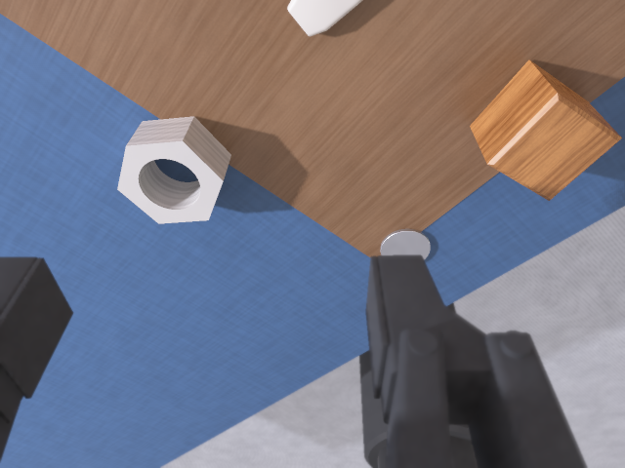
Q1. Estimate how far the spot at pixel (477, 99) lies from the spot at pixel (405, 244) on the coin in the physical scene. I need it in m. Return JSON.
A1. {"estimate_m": 0.077}

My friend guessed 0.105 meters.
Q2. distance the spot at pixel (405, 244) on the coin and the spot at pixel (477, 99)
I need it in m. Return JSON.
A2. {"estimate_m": 0.077}

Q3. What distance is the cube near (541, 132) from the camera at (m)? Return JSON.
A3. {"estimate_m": 0.158}

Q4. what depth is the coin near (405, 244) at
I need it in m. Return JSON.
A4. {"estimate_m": 0.231}

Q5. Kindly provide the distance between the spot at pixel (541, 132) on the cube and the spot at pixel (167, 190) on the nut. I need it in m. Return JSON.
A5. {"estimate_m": 0.149}

